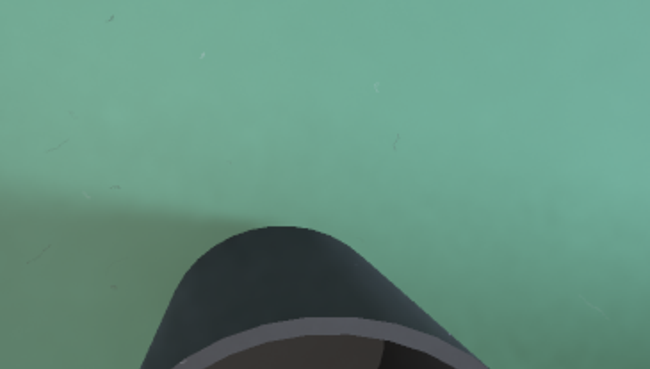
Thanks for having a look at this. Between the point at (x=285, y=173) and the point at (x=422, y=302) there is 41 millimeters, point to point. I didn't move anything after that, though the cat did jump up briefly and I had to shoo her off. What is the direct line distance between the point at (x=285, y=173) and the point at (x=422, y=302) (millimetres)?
41
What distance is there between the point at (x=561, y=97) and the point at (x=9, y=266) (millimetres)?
118
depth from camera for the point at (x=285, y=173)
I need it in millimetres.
201
